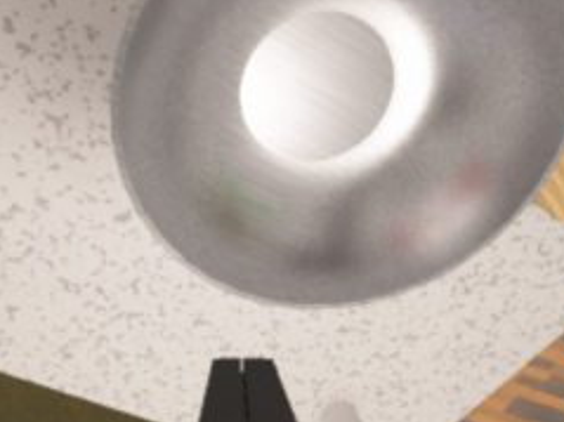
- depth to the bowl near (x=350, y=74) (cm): 20.8
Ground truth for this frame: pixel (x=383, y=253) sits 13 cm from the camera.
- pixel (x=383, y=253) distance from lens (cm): 13
